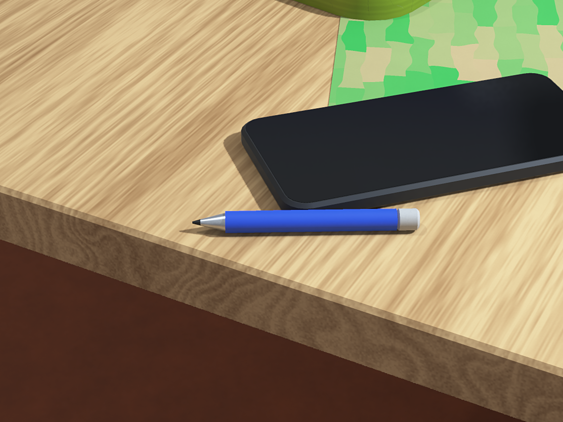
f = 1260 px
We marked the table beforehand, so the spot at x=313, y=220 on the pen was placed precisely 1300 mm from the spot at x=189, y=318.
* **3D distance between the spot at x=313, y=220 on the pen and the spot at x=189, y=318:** 1300 mm
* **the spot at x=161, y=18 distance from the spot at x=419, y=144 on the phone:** 204 mm
